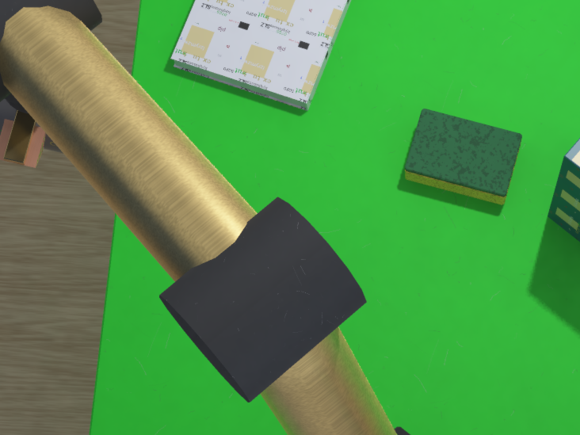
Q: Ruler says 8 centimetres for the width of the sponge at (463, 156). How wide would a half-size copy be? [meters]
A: 0.04
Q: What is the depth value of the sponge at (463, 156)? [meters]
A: 1.84
